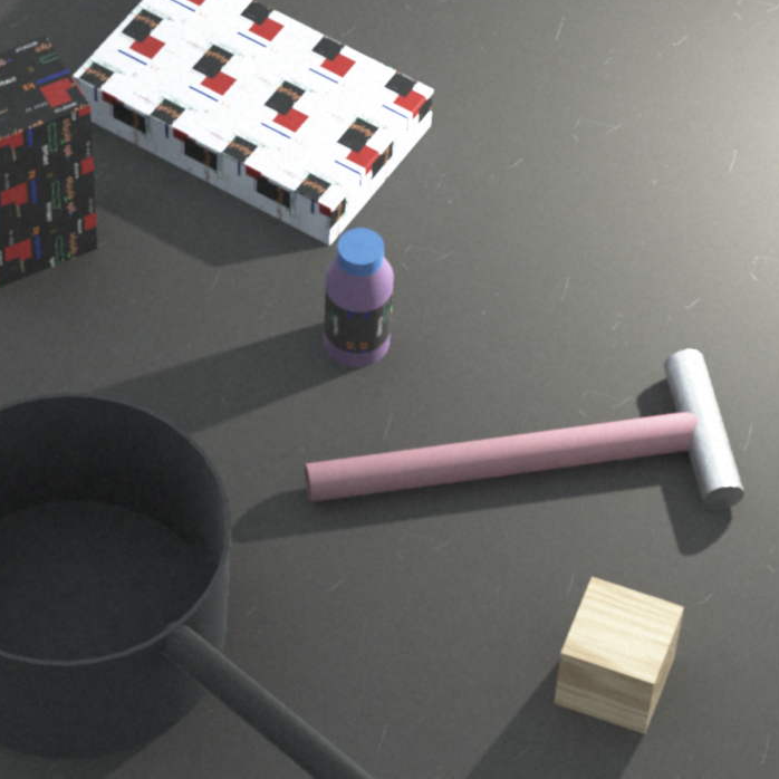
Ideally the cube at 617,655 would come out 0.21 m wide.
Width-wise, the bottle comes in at 0.04 m.
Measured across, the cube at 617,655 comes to 0.06 m.
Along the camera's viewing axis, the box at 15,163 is 2.36 m out.
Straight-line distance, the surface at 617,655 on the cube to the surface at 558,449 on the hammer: 0.18 m.
